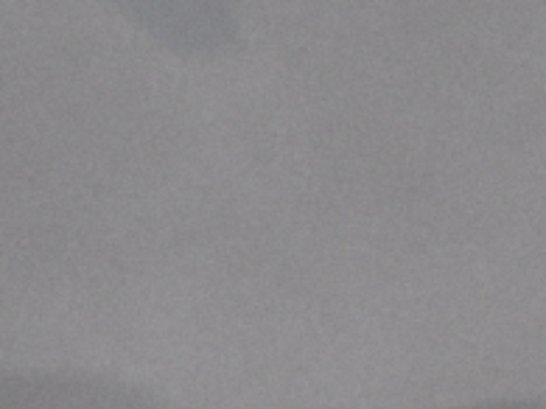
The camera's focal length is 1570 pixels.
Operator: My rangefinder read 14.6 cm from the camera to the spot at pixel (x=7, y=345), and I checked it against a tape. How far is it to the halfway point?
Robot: 7.3 cm
